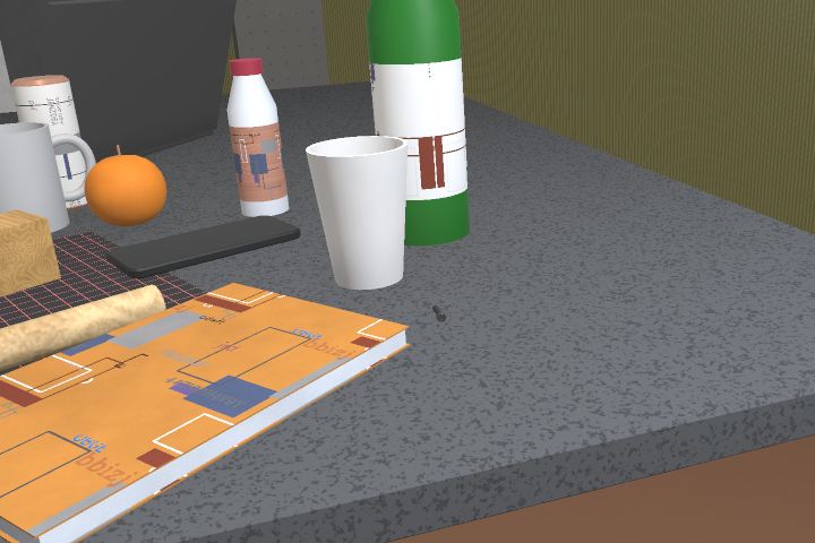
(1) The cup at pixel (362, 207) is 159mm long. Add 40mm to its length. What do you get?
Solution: 199mm.
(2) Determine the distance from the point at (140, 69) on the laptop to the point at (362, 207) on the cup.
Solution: 833mm.
